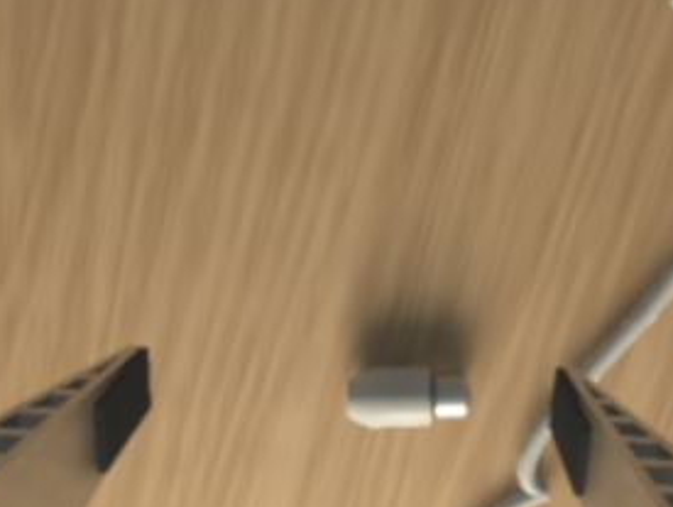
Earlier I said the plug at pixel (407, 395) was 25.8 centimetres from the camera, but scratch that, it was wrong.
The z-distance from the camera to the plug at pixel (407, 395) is 24.9 centimetres.
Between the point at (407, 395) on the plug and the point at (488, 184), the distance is 7.5 centimetres.
